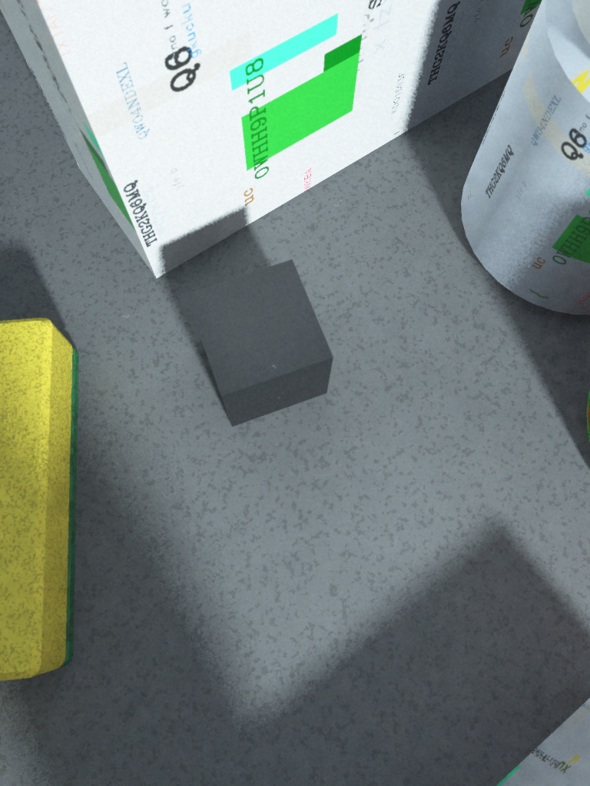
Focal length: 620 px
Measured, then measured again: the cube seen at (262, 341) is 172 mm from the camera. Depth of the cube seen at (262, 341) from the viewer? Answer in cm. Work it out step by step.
Depth = 17.2 cm (your figure)
No estimate is needed, so the answer is 17.2 cm.
